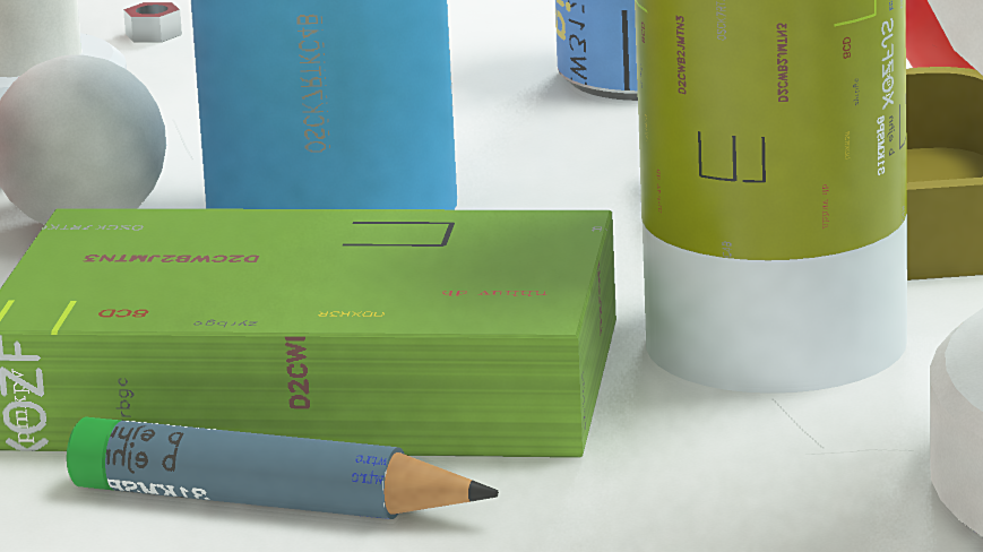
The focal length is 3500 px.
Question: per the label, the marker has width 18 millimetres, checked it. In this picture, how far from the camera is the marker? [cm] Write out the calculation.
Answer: Physical span = 1.8 cm (given)
Edges: (279, 506), (286, 437)
Apparent span = √((286 - 279)² + (506 - 437)²) = 69 px
Depth = focal length × physical span / apparent span = 3500 × 1.8 / 69 = 91.3 cm
